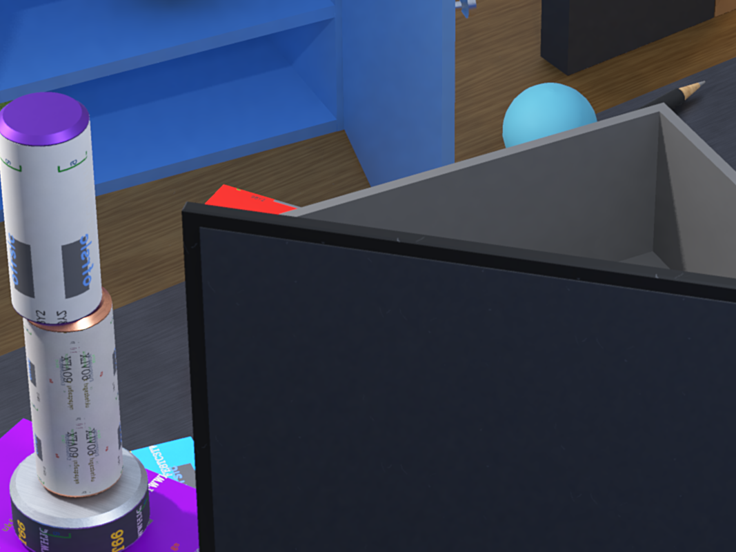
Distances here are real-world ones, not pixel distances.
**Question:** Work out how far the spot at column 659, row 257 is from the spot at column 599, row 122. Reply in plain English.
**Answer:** It's about 0.13m.

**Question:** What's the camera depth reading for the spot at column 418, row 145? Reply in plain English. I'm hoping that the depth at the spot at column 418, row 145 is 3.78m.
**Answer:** Around 3.71m.

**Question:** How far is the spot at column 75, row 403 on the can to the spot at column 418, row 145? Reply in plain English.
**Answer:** The distance is about 1.72m.

